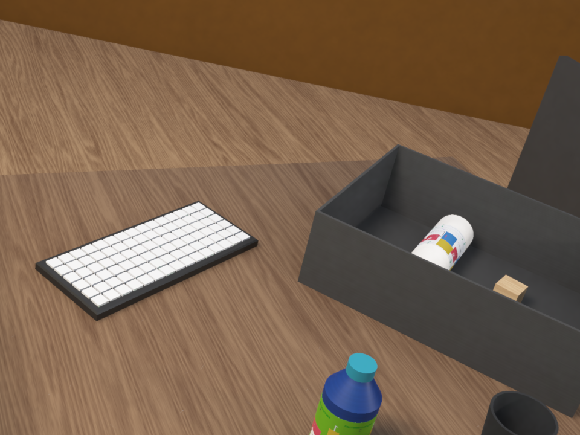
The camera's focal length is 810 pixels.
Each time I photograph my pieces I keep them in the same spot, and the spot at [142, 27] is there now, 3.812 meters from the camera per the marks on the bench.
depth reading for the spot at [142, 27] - 3.812 meters.
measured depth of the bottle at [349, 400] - 0.823 meters.
